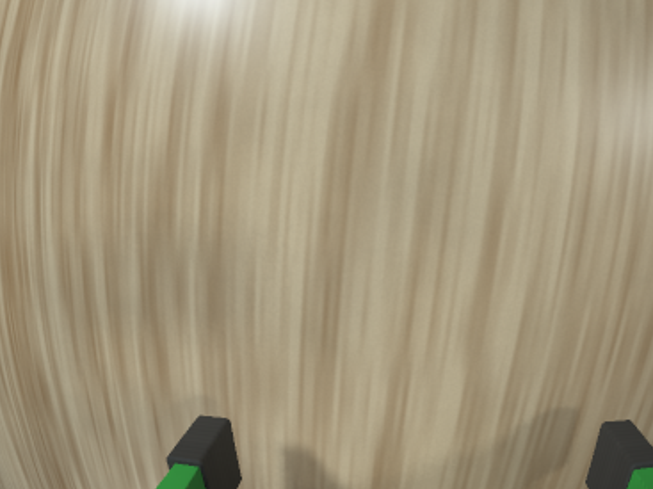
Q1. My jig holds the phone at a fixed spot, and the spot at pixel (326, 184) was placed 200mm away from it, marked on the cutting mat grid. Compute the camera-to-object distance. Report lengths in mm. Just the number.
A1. 200

